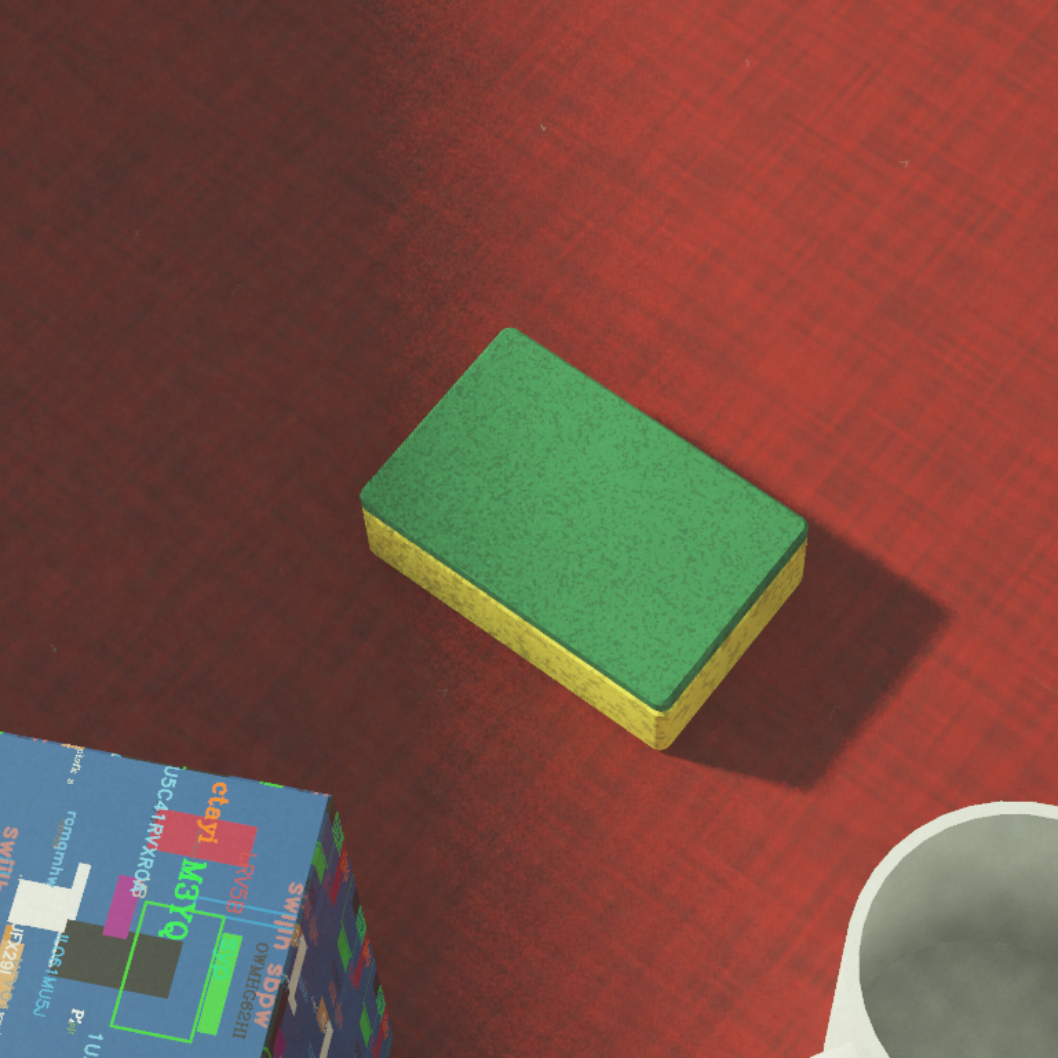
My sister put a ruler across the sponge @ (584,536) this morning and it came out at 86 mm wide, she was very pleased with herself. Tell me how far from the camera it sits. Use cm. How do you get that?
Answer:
Physical span ≈ 8.6 cm (from the question)
Opposite edges: (505, 643), (659, 423)
Apparent span = √((659 − 505)² + (643 − 423)²) = 269 px
Focal length ≈ 3010 px
Distance = focal length × physical span ÷ apparent span = 3010 × 8.6 ÷ 269 = 96.2 cm
